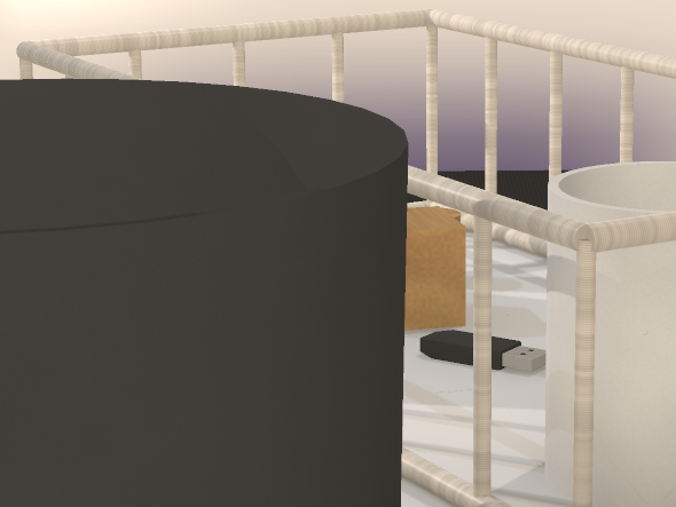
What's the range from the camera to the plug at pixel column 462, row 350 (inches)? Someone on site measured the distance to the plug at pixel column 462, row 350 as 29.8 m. That 29.8 m doesn't fit this picture. I'd estimate 29.8 inches.
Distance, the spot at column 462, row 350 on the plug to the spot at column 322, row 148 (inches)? My estimate is 7 inches.
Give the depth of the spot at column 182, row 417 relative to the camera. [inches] About 18.3 inches.
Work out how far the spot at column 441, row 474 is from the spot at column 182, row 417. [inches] Estimated: 6.7 inches.
